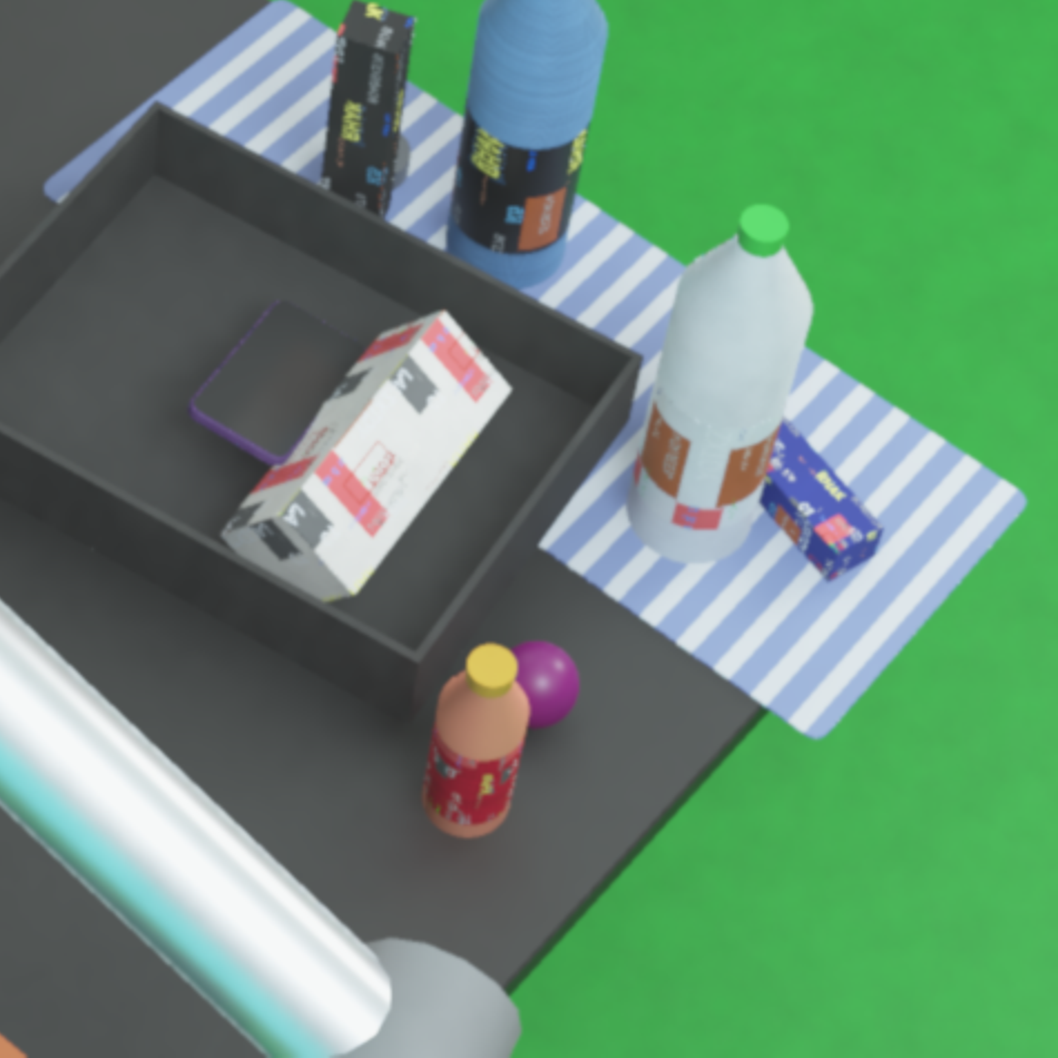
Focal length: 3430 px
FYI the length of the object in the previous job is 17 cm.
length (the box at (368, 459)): 21 cm.
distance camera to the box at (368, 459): 224 cm.
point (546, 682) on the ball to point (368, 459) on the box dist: 19 cm.
